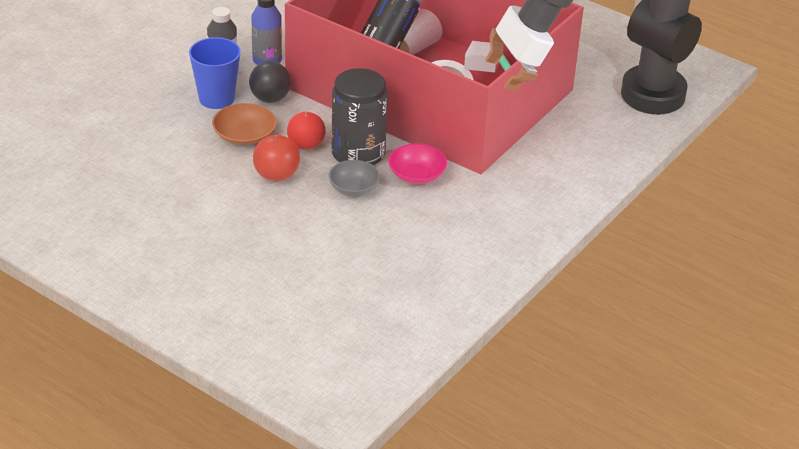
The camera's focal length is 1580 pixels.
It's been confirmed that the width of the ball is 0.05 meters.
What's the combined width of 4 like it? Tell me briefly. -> It works out to 0.2 meters.
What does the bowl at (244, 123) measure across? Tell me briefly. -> 0.08 meters wide.
